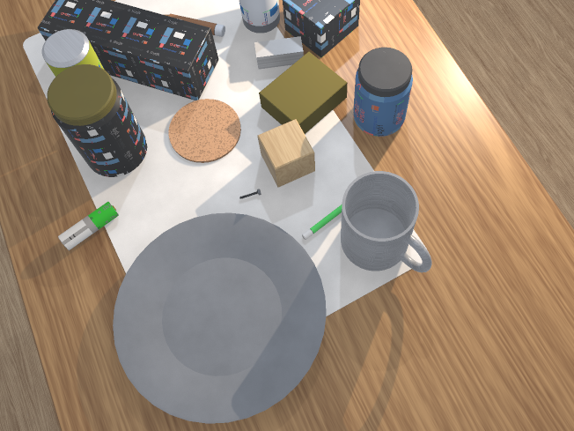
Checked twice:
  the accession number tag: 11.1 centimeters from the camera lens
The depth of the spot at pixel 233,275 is 74.3 centimeters.
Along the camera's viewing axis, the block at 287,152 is 74.8 centimeters out.
